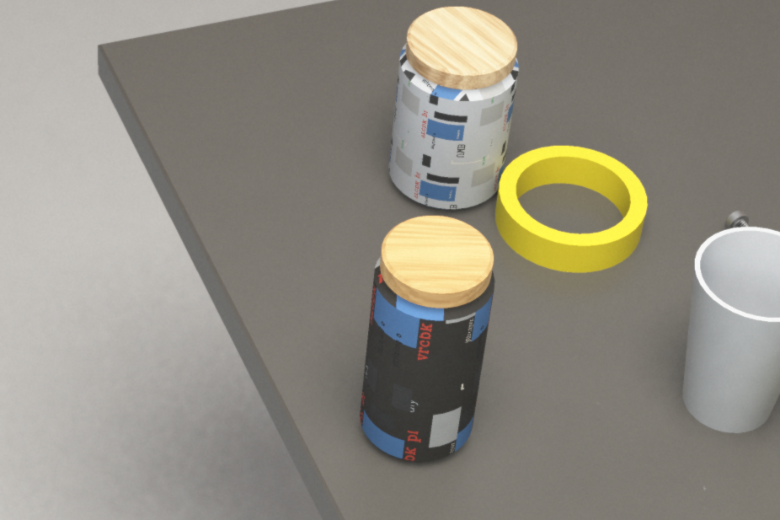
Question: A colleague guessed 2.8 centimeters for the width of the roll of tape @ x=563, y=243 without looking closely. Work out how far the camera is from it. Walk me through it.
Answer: Physical size: about 9.6 cm
Edges: (498, 194), (643, 223)
Size in the image = sqrt((643 - 498)^2 + (223 - 194)^2) = 148 px
Focal length: about 2110 px
Distance from the camera = focal length * physical size / size in the image = 2110 * 9.6 / 148 = 136.9 cm
